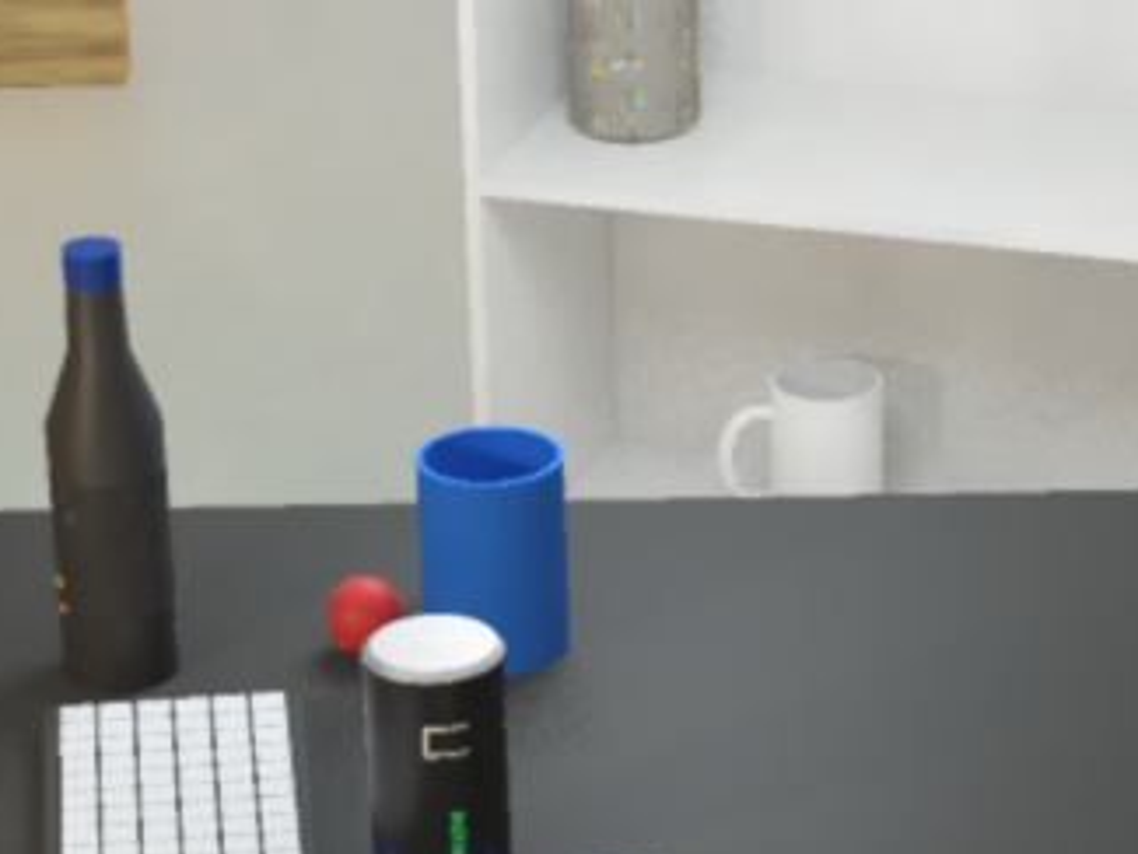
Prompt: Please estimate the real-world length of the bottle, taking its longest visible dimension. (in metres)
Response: 0.24 metres

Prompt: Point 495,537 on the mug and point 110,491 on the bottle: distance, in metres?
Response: 0.19 metres

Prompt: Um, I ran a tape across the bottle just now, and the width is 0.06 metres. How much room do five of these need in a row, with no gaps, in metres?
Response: 0.3 metres

